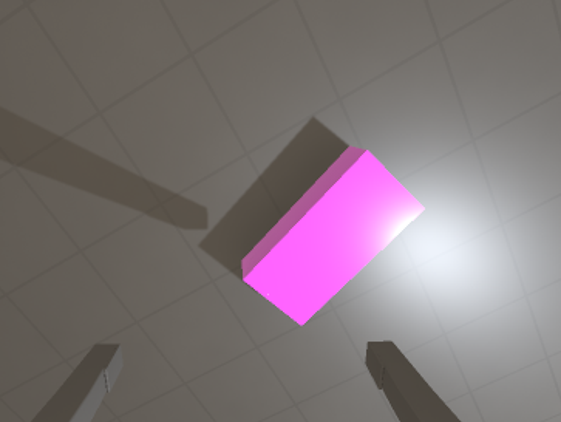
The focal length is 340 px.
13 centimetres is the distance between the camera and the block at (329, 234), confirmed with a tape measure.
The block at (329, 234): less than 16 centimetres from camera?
yes
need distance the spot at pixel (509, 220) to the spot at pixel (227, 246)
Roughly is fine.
12 centimetres
